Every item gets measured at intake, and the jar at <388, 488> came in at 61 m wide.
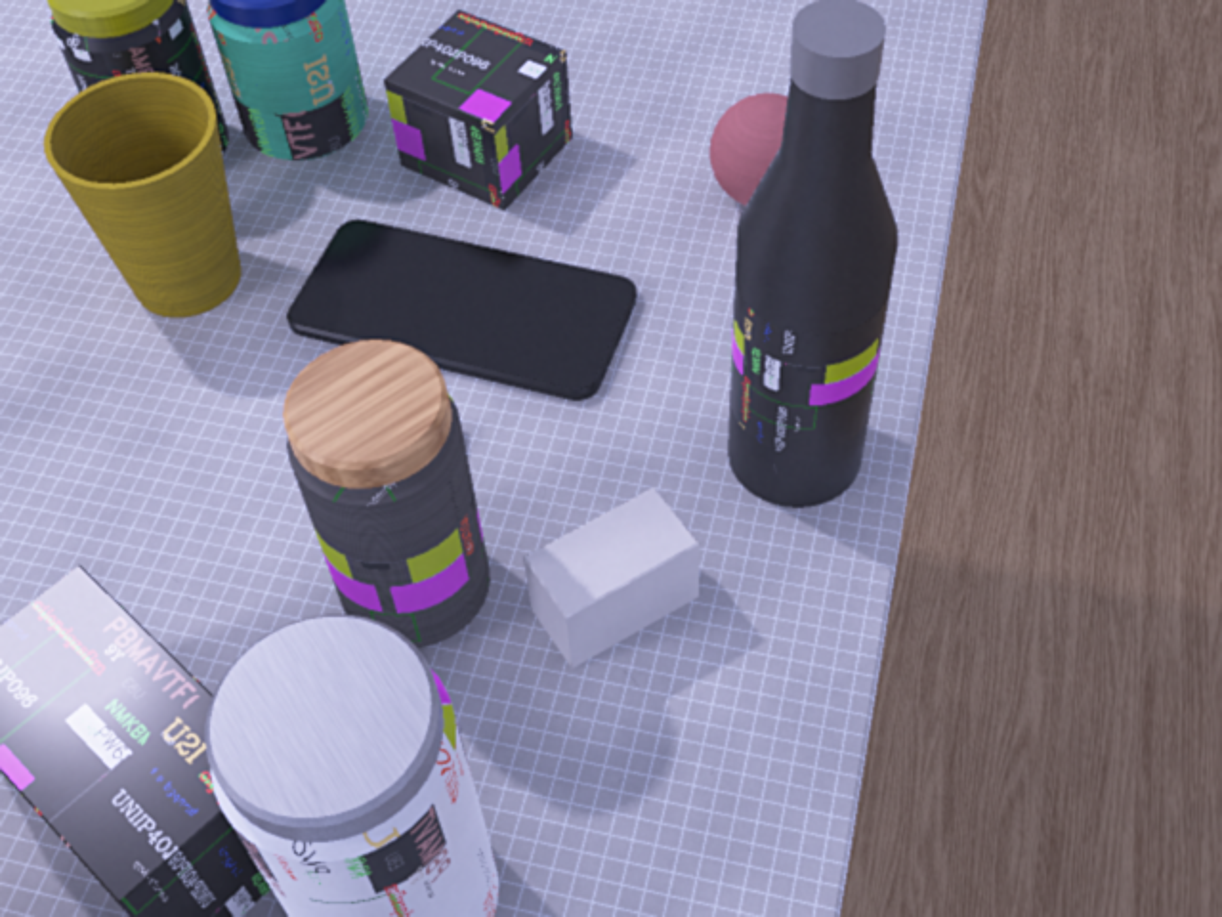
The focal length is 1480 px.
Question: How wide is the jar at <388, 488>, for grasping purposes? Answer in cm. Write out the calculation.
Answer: 61 m can't be right, so I'll go by the picture.
Depth ~ 54.4 cm
Edge pixels: (311, 520), (469, 467)
Apparent span = sqrt((469 - 311)**2 + (520 - 467)**2) = 167 px
Actual span = depth * apparent span / focal length = 54.4 * 167 / 1480 = 6.1 cm
